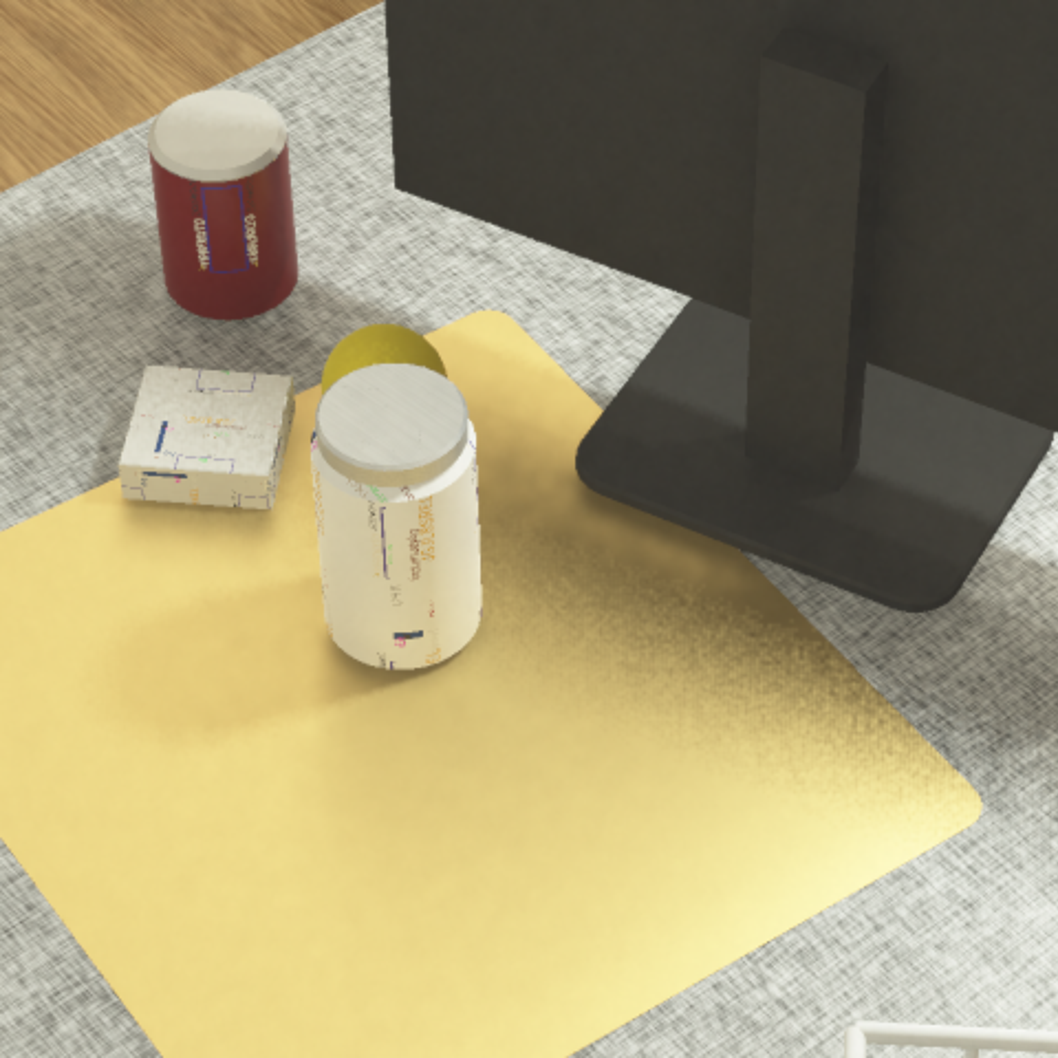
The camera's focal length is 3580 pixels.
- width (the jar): 0.08 meters
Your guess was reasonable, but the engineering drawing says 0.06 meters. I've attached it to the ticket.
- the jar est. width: 0.06 meters
